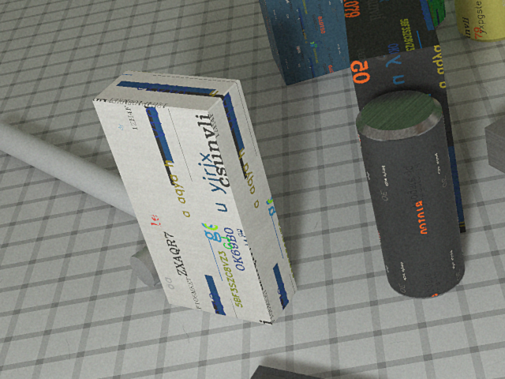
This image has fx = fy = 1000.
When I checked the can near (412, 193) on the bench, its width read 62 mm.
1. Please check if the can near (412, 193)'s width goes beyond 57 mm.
yes
